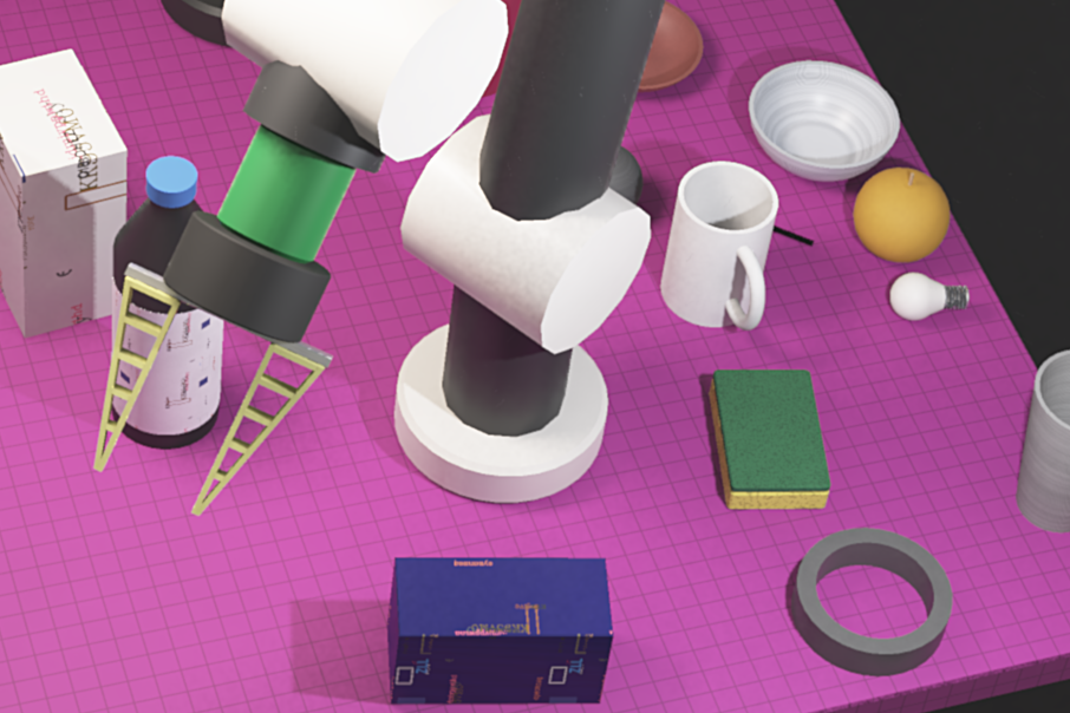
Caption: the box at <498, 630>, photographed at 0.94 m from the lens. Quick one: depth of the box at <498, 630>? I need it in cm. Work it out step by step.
Distance from the camera ≈ 94.0 cm, as given
Answer: 94.0 cm
